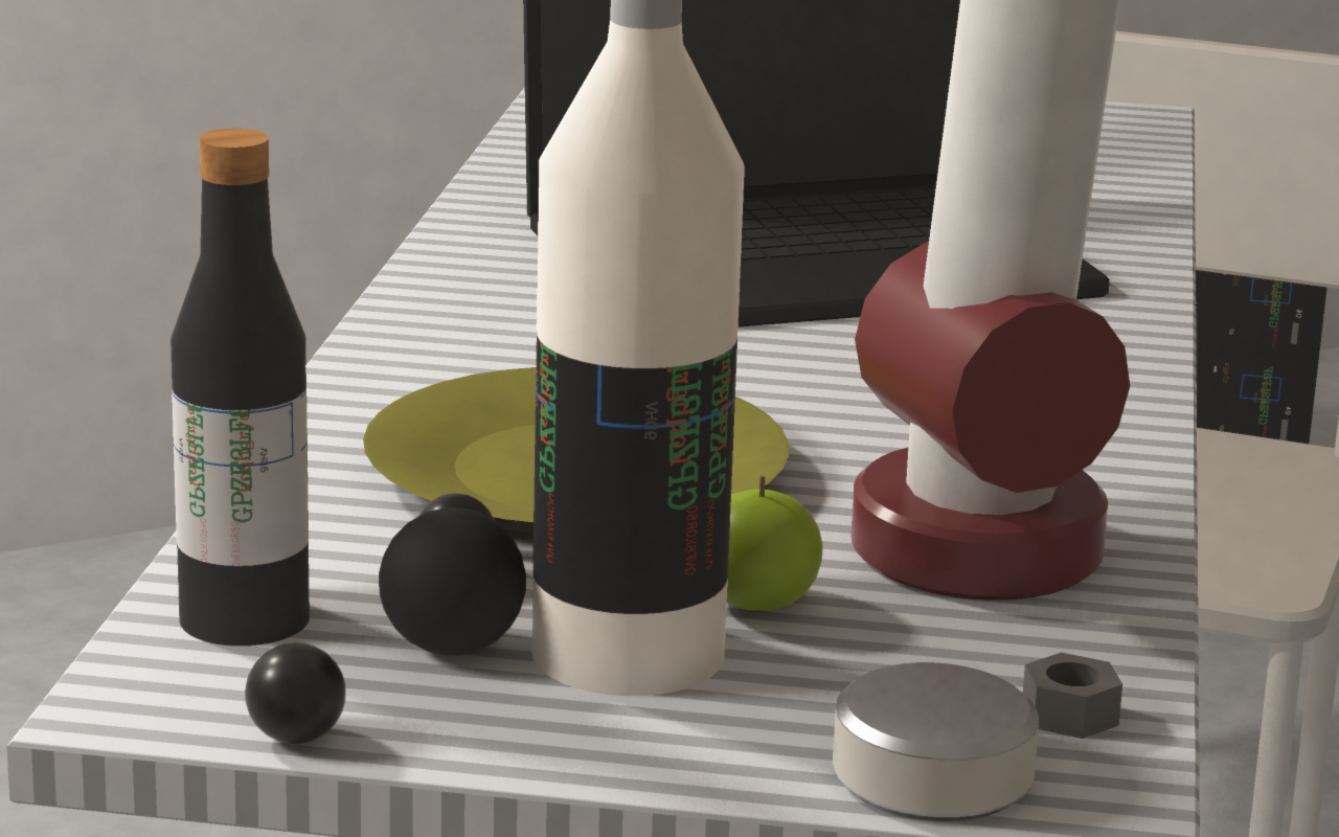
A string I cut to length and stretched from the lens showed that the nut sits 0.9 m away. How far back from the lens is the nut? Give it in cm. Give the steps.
Depth ≈ 90.0 cm (your figure)
Answer: 90.0 cm
